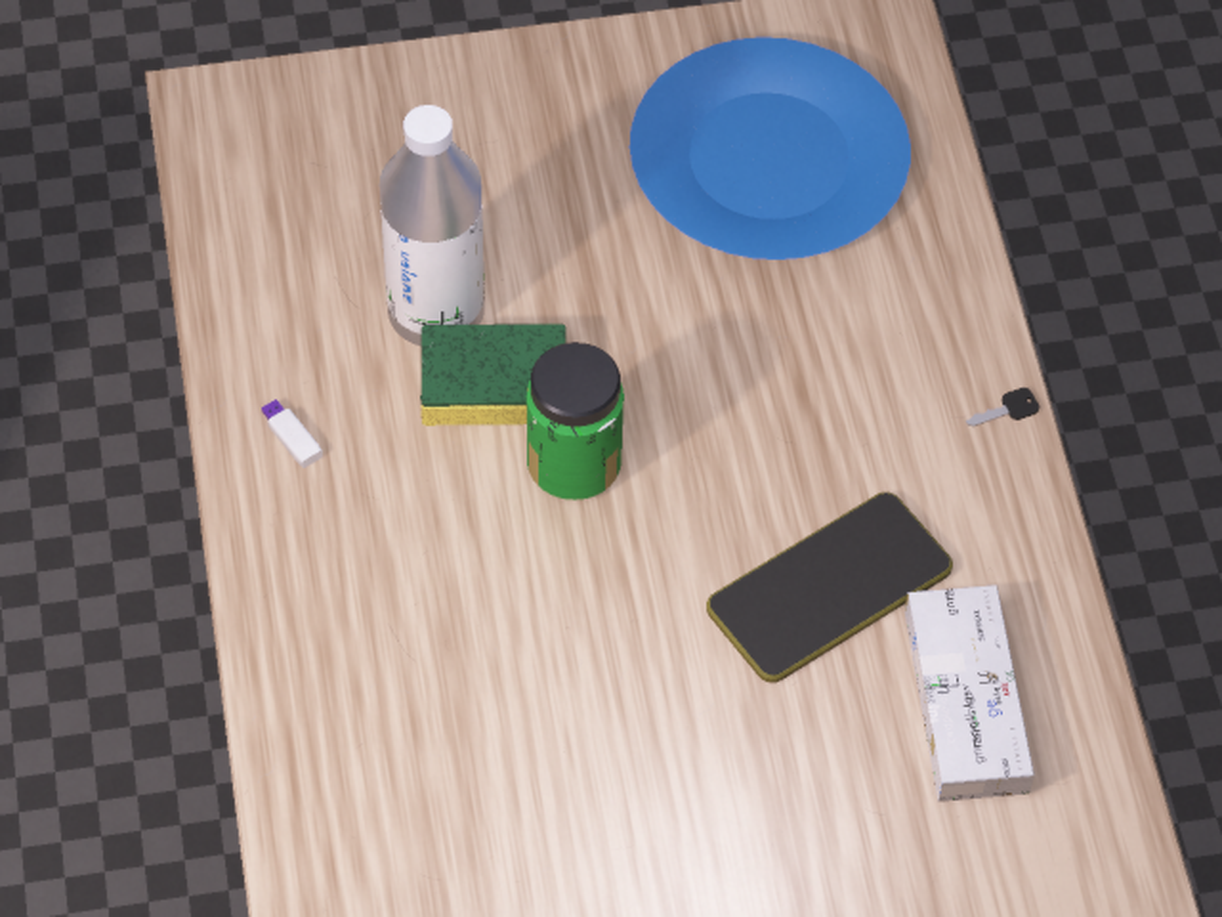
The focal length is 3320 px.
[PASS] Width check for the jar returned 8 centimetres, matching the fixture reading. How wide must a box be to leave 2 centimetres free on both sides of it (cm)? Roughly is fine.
12 centimetres

